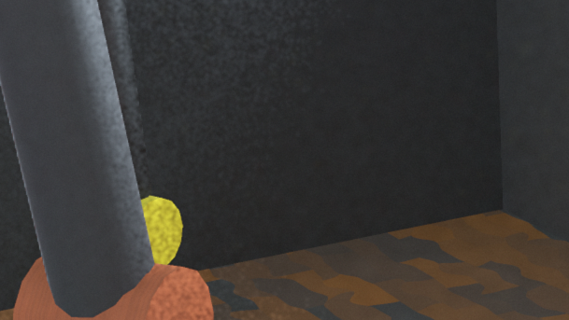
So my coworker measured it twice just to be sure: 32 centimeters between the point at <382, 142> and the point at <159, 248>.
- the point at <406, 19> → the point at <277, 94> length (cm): 12
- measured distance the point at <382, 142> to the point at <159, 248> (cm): 32
